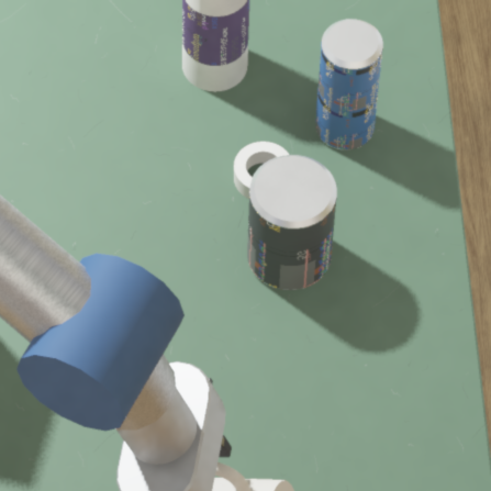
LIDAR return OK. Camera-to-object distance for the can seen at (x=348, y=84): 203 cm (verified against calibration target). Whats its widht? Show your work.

Depth ~ 203.0 cm (your figure)
Endpoints: (318, 81), (378, 87)
Apparent size = sqrt((378 - 318)**2 + (87 - 81)**2) = 60 px
Focal length ~ 2850 px
True size = depth * apparent size / focal length = 203.0 * 60 / 2850 = 4.3 cm
